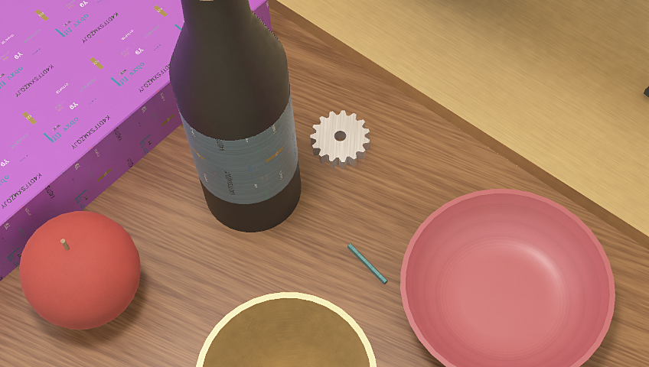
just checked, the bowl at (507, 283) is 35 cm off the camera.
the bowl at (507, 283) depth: 35 cm
